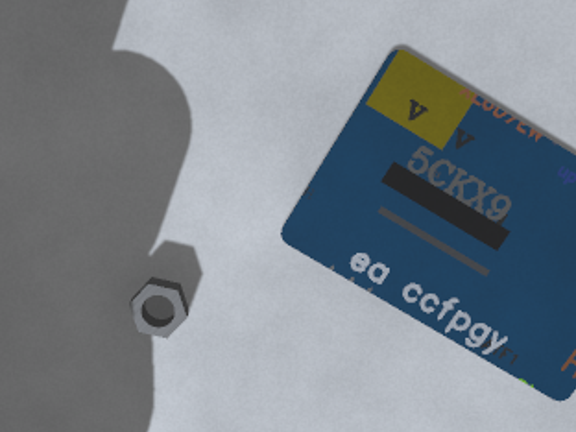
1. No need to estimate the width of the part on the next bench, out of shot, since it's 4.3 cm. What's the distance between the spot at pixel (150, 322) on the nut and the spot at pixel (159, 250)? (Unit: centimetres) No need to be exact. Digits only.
2
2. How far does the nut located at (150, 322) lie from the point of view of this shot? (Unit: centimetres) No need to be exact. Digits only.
24
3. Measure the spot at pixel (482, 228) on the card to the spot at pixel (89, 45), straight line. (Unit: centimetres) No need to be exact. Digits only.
10
